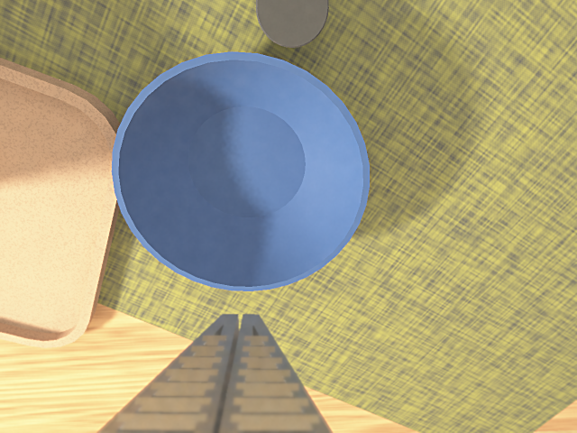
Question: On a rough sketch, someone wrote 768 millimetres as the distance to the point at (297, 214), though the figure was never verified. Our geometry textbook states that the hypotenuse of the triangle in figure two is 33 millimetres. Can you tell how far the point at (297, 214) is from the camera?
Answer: 219 millimetres

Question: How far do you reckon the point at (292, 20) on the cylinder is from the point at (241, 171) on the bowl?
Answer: 83 millimetres

